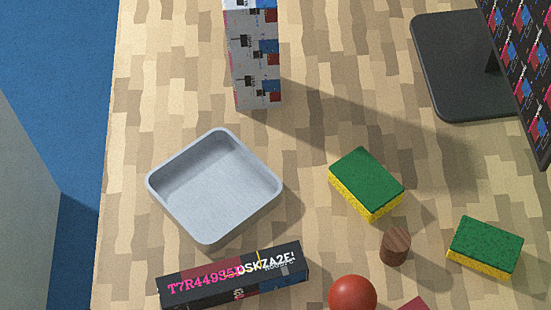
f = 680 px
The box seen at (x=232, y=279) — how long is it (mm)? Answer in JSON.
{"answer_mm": 186}
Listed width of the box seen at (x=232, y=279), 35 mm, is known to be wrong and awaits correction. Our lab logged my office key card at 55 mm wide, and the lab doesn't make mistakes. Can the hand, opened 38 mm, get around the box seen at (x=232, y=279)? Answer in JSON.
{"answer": false}
